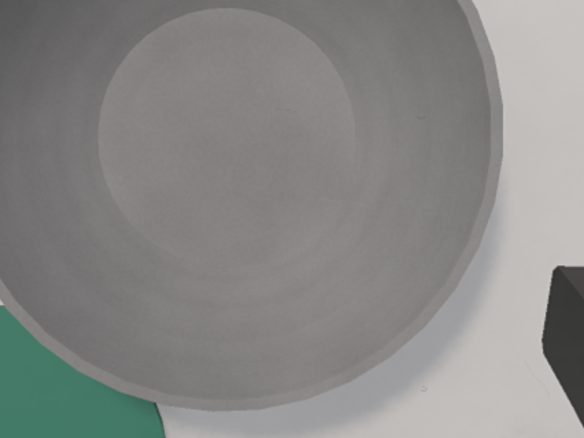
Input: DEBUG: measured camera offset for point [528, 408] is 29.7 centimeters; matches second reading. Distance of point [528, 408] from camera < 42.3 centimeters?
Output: Yes.
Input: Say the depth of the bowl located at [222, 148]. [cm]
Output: Around 27.8 centimeters.
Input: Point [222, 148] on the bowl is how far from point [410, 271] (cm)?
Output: Around 7.2 centimeters.
